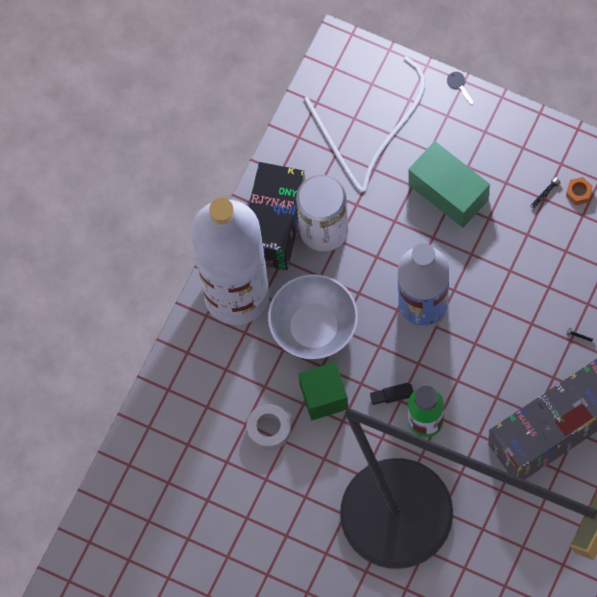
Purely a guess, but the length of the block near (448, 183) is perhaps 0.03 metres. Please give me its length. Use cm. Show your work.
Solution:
Distance ≈ 381.6 cm
Edges: (417, 159), (480, 208)
Size in the image = √((480 − 417)² + (208 − 159)²) = 80 px
Focal length ≈ 2830 px
Actual size = distance × size in the image / focal length = 381.6 × 80 / 2830 = 10.8 cm
